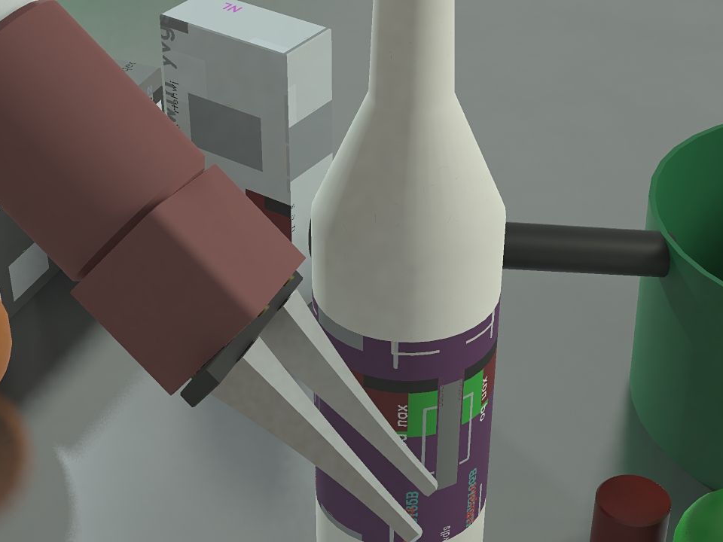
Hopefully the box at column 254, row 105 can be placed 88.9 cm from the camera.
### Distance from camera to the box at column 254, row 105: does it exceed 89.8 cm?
no

